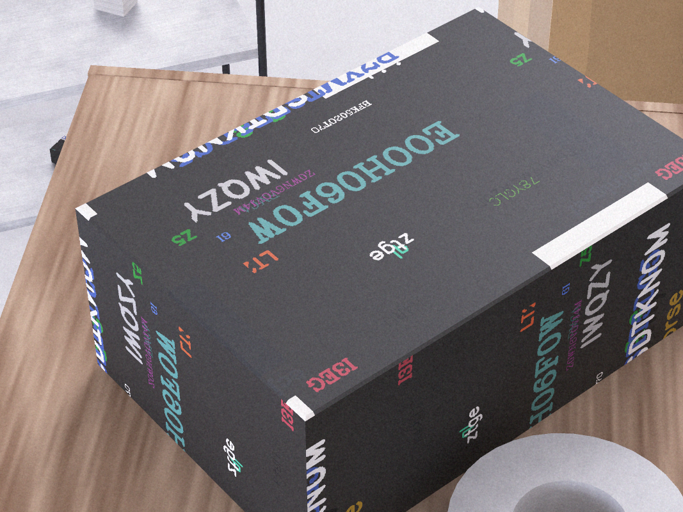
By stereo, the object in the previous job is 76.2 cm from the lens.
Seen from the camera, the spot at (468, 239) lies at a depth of 47 cm.
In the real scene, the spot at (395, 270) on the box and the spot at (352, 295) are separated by 1.5 cm, point to point.
